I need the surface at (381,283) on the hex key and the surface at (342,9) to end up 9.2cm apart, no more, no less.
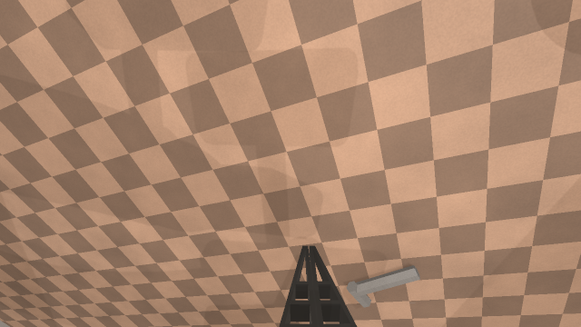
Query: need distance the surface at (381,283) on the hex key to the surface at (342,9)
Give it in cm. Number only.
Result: 16.1
